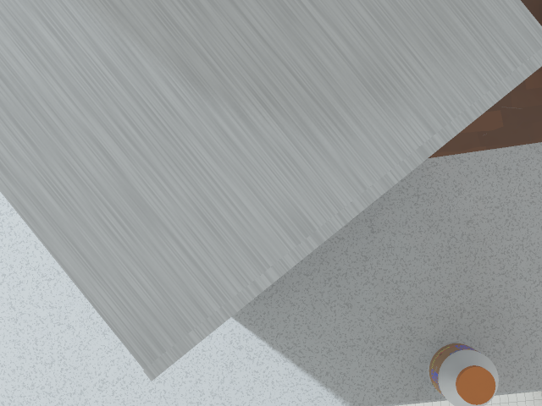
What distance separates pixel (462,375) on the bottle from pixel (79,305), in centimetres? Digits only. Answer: 35.5
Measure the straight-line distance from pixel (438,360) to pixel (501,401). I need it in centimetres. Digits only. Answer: 98.9
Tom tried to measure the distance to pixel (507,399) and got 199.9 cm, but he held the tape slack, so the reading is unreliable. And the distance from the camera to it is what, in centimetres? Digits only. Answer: 216.4
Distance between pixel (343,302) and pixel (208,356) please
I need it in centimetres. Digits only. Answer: 12.9
